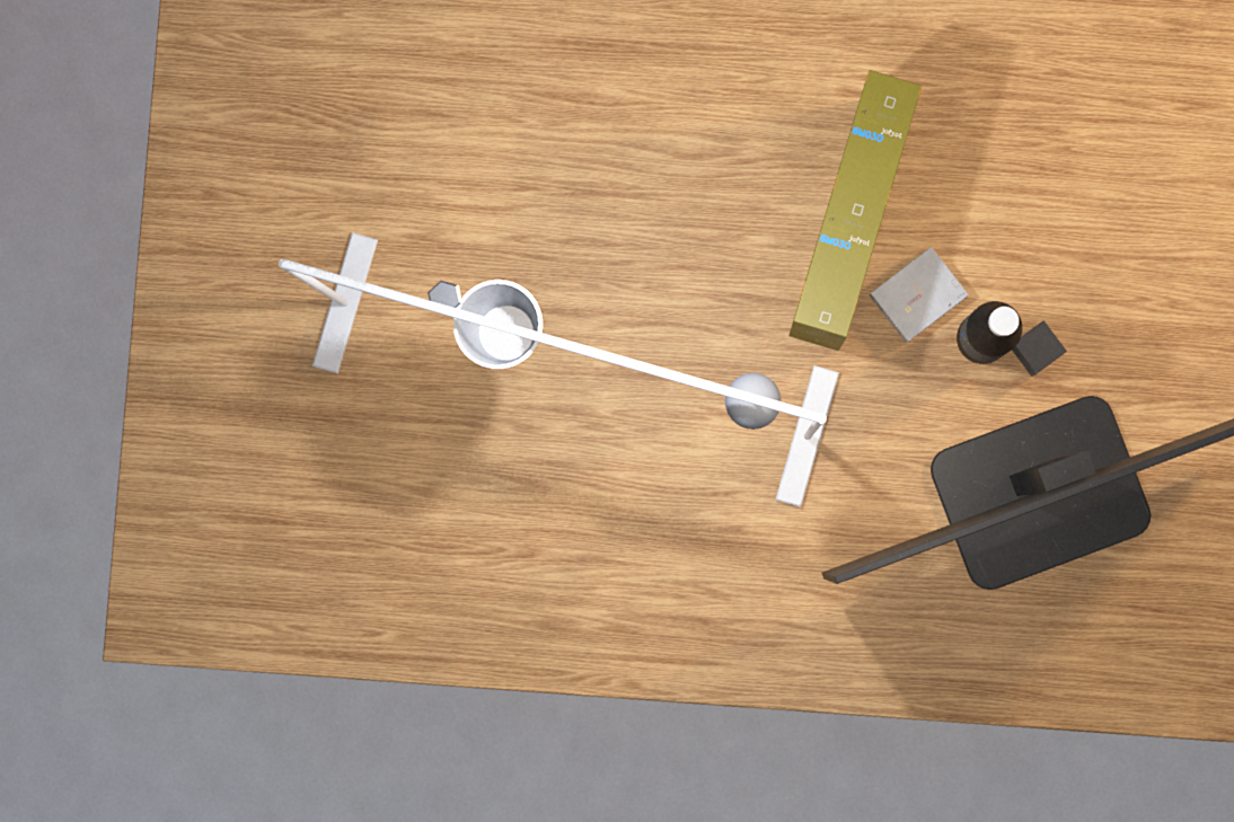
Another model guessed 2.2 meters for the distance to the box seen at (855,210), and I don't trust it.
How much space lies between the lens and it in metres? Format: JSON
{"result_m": 2.76}

